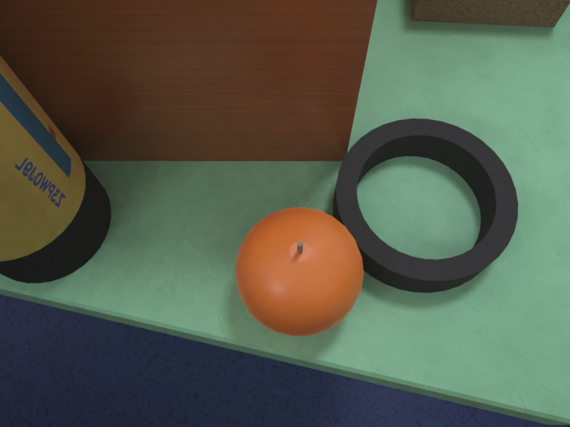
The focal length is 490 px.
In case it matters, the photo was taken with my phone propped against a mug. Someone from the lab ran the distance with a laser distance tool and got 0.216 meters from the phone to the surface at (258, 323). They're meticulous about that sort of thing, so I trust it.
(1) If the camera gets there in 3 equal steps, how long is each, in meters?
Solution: 0.072 meters
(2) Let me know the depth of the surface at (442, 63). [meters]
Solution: 0.273 meters
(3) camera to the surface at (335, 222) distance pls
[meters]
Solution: 0.192 meters
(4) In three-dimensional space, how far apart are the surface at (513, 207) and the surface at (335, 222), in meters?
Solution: 0.084 meters
